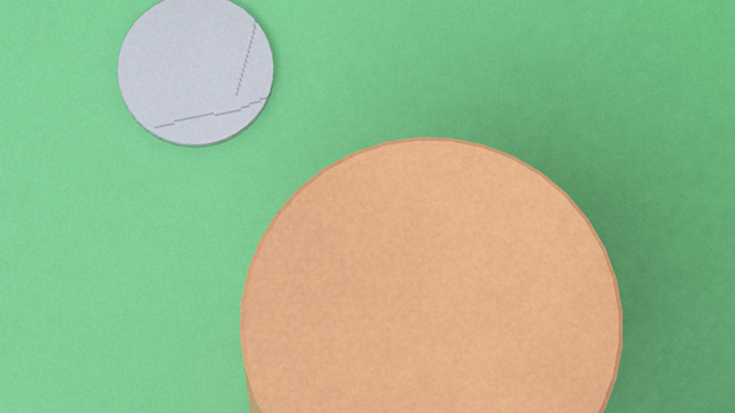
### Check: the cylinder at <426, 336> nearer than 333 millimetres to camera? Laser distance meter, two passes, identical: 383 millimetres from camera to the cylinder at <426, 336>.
no

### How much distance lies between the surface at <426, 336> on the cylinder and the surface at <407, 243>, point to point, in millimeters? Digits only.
15

